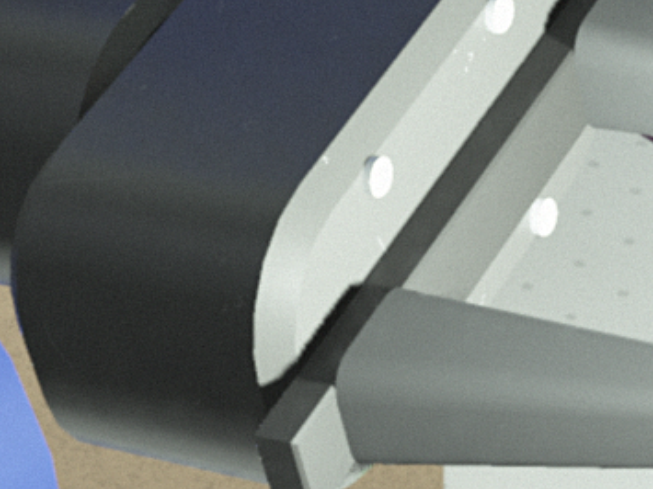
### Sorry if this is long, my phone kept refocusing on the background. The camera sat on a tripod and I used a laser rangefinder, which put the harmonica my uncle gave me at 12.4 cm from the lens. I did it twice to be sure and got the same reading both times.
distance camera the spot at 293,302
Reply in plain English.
The range from the camera to the spot at 293,302 is 39.7 cm.

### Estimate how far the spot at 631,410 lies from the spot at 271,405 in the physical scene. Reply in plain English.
A straight line from the spot at 271,405 to the spot at 631,410 would be 4.5 cm long.

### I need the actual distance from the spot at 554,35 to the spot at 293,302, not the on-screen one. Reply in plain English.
Between the spot at 554,35 and the spot at 293,302, the distance is 6.5 cm.

